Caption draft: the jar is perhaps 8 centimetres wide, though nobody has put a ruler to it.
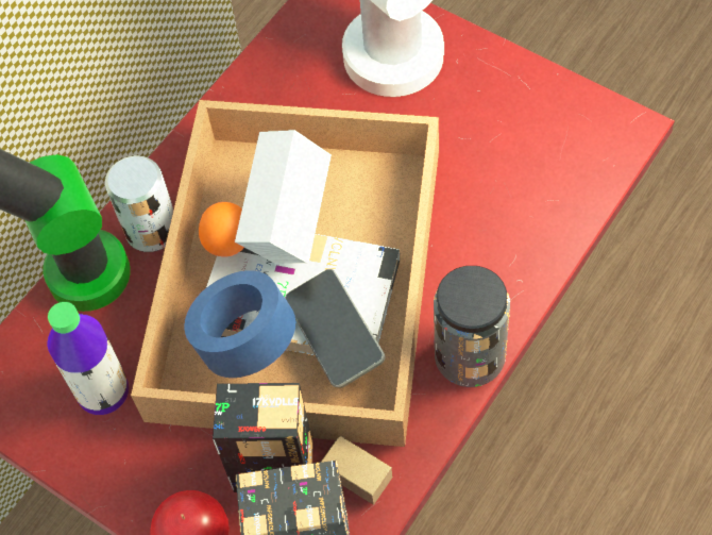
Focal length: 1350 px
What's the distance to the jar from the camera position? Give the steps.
Real size ~ 8.0 cm
Endpoints: (434, 325), (508, 325)
Size in the image = 508 - 434 = 74 px
Distance from the camera = focal length * real size / size in the image = 1350 * 8.0 / 74 = 145.9 cm
